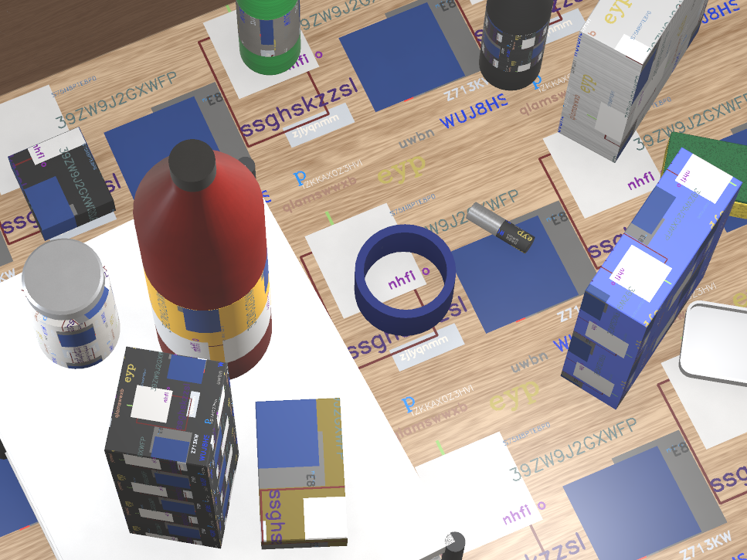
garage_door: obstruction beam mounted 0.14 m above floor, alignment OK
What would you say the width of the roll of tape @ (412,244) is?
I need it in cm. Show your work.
Distance from the camera ≈ 212.0 cm
Endpoints: (354, 280), (454, 280)
Size in pixels = 454 − 354 = 100 px
Focal length ≈ 2320 px
Real size = distance from the camera × size in pixels / focal length = 212.0 × 100 / 2320 = 9.1 cm
